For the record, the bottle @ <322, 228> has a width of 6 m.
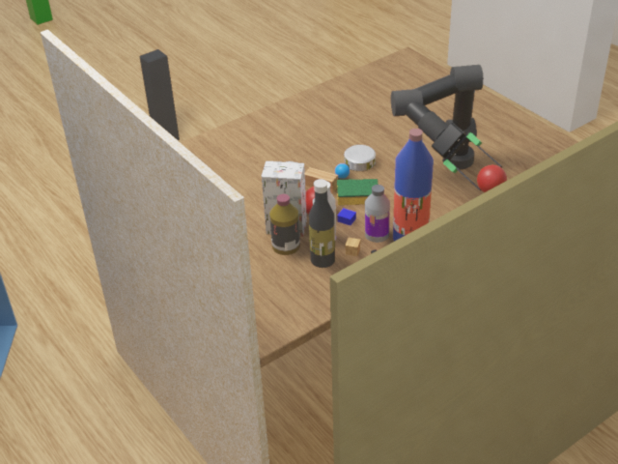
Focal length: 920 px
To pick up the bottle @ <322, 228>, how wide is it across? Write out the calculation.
6 m can't be right, so I'll go by the picture.
Depth ≈ 213.0 cm
Edges: (309, 223), (334, 223)
Apparent size = 334 - 309 = 25 px
True size = depth * apparent size / focal length = 213.0 * 25 / 920 = 5.8 cm
